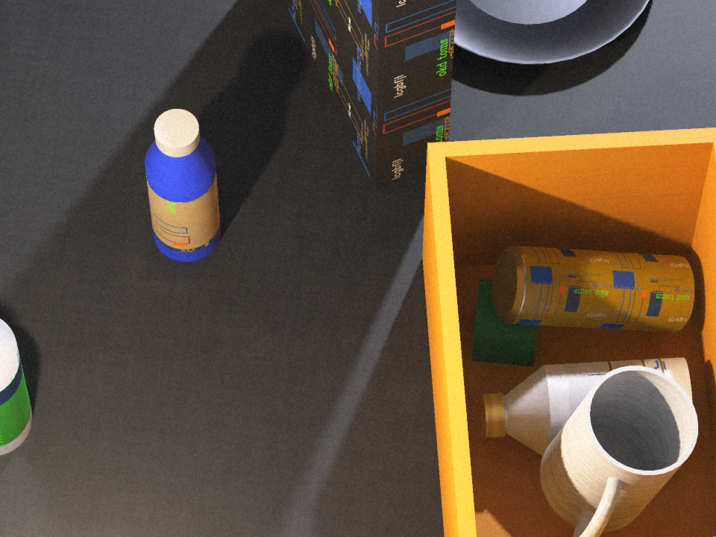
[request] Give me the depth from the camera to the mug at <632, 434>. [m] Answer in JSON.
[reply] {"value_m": 2.15}
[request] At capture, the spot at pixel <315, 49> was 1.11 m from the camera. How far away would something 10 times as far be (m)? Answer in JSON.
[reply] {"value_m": 11.1}
